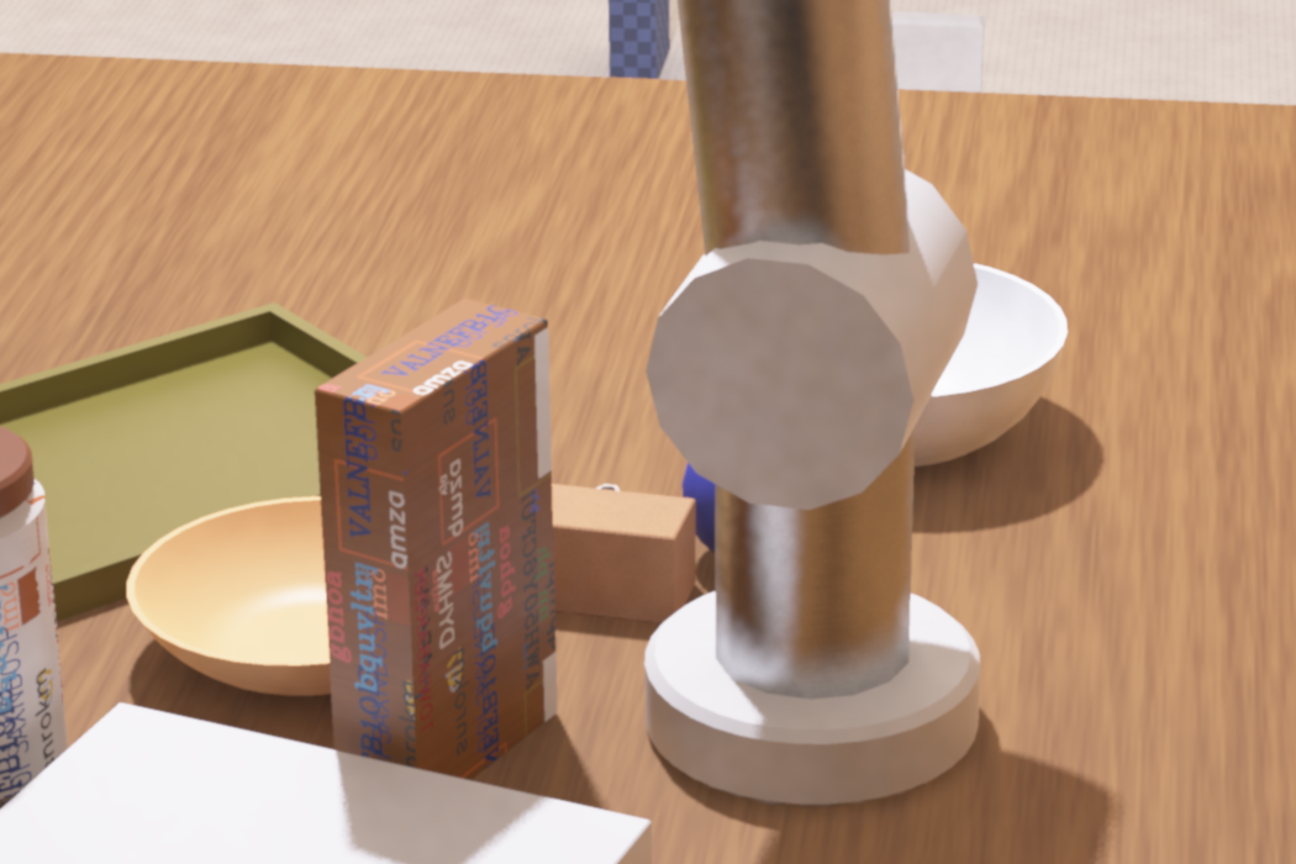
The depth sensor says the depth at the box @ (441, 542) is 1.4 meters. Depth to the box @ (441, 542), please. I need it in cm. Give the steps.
Depth = 140.0 cm (from the question)
Answer: 140.0 cm
